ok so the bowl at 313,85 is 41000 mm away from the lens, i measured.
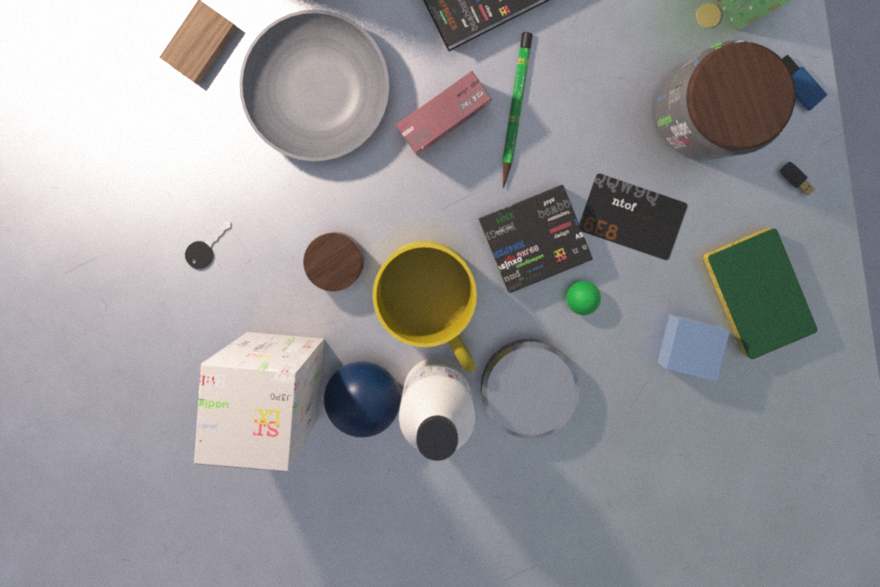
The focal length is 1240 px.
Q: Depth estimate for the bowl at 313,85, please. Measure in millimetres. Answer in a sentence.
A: 41000 mm can't be right. It looks like about 1087 mm.
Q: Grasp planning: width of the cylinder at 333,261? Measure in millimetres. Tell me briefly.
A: Looks like 52 mm.
